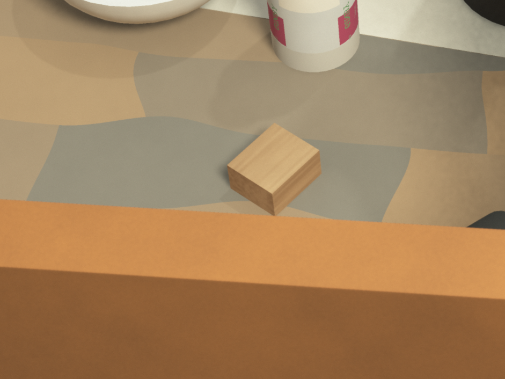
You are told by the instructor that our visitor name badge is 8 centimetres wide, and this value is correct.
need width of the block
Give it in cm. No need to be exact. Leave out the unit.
4
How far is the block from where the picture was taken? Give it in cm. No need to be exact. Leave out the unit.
96
